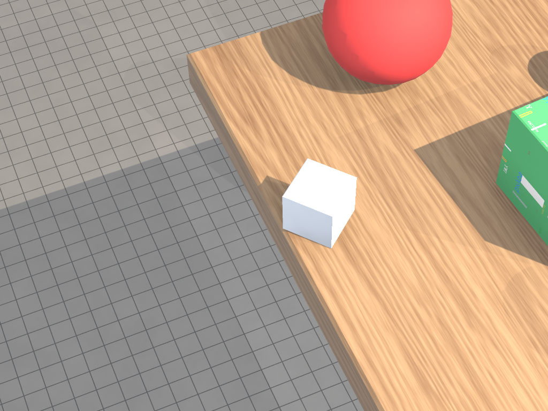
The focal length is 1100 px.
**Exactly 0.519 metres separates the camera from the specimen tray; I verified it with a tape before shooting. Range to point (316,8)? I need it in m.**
2.047

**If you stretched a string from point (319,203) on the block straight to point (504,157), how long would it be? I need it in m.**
0.11

